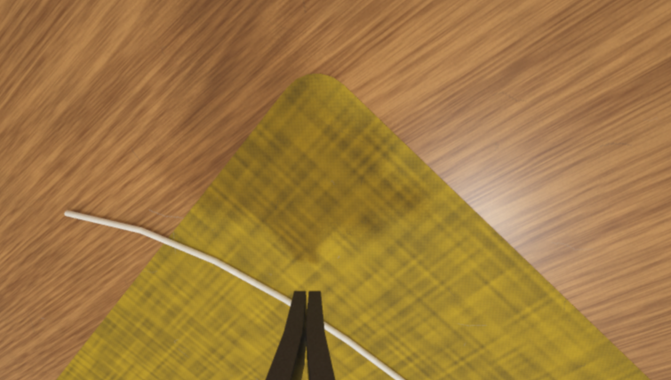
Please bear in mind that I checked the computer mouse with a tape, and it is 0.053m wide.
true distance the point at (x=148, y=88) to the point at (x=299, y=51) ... 0.077m
